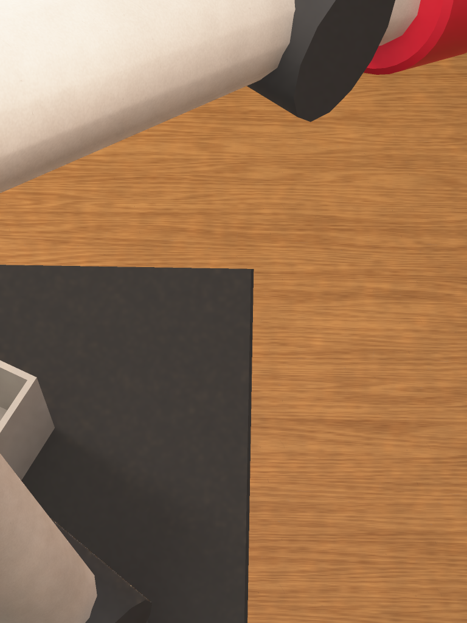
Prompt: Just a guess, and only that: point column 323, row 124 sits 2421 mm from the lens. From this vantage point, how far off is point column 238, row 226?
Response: 1960 mm

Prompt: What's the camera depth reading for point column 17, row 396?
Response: 666 mm

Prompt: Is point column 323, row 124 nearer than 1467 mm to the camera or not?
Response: no

